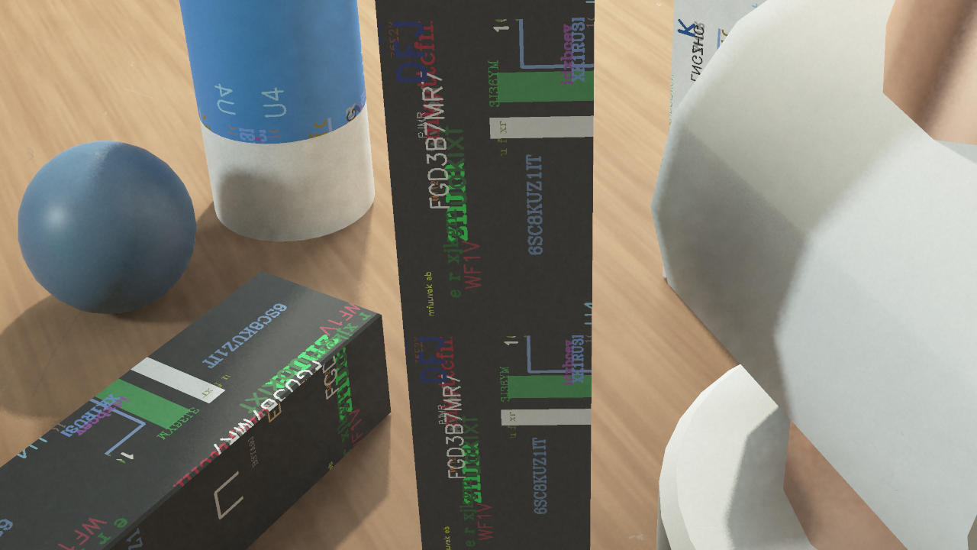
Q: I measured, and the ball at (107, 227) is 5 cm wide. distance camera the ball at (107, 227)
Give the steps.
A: True size ≈ 5.0 cm (from the question)
Opposite edges: (17, 227), (196, 227)
Size in pixels = 196 - 17 = 179 px
Focal length ≈ 1410 px
Distance = focal length × true size / size in pixels = 1410 × 5.0 / 179 = 39.4 cm
